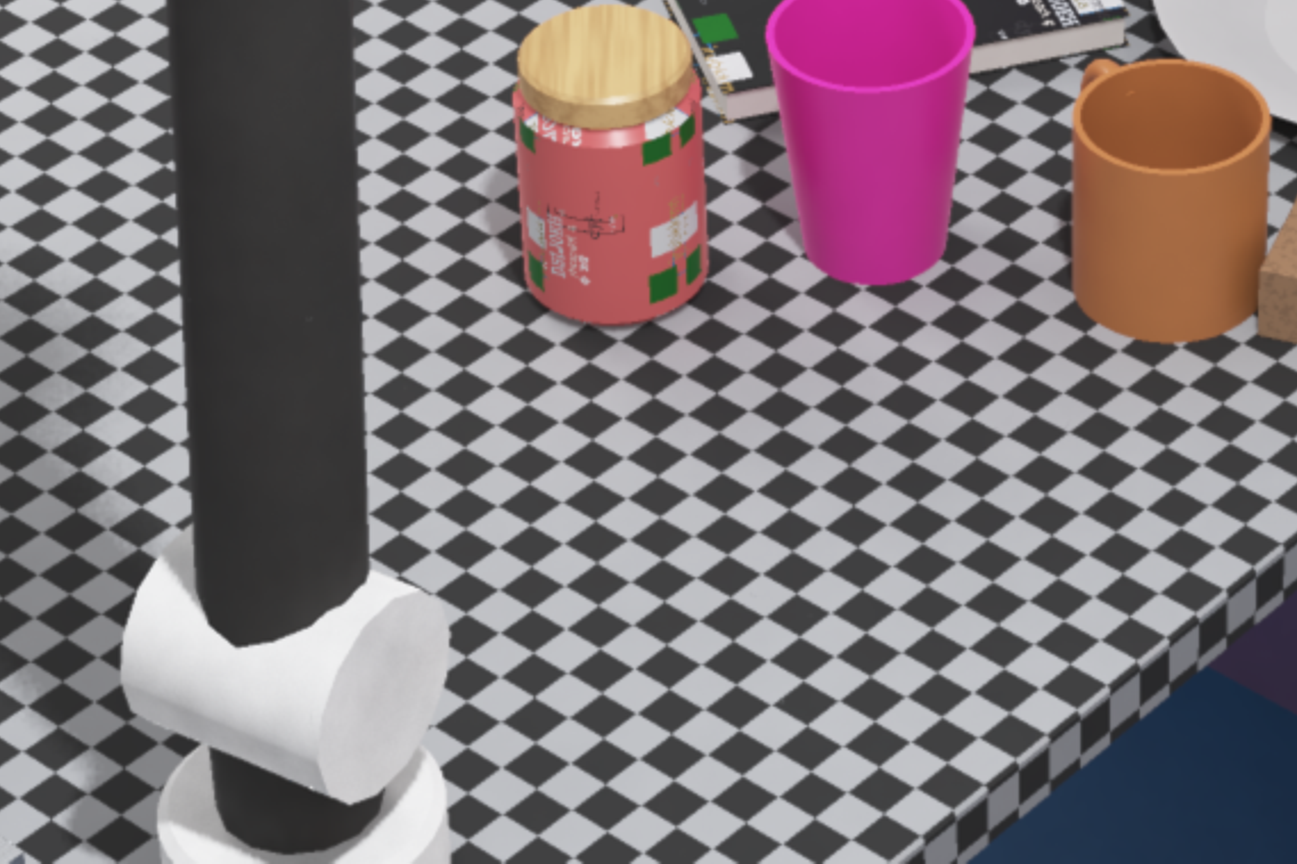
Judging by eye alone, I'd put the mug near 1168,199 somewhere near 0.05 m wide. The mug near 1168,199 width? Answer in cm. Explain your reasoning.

Distance ≈ 215.1 cm
Opposite edges: (1072, 200), (1266, 200)
Apparent size = 1266 − 1072 = 194 px
Focal length ≈ 5520 px
True size = distance × apparent size ÷ focal length = 215.1 × 194 ÷ 5520 = 7.6 cm
